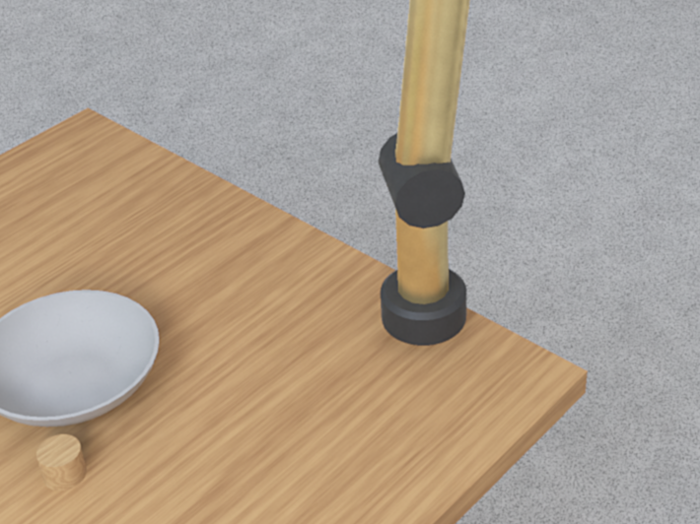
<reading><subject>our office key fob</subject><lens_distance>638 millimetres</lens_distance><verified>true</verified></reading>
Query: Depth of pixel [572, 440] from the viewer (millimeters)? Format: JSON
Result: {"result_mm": 1788}
